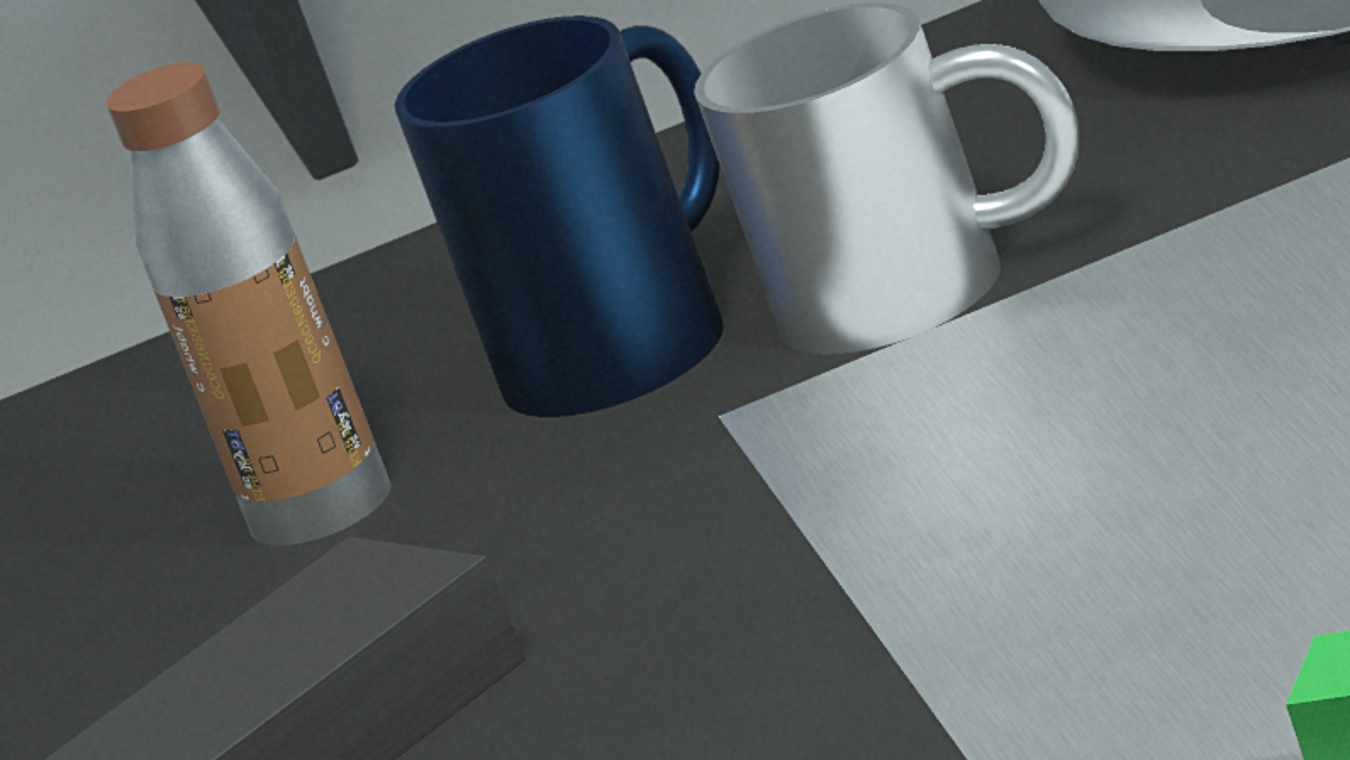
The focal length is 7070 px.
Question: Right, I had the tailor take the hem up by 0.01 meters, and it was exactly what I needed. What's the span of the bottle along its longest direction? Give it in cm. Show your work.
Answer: Depth ≈ 205.1 cm
Edges: (149, 72), (330, 533)
Size in pixels = √((330 - 149)² + (533 - 72)²) = 495 px
Physical size = depth · size in pixels / focal length = 205.1 · 495 / 7070 = 14.4 cm
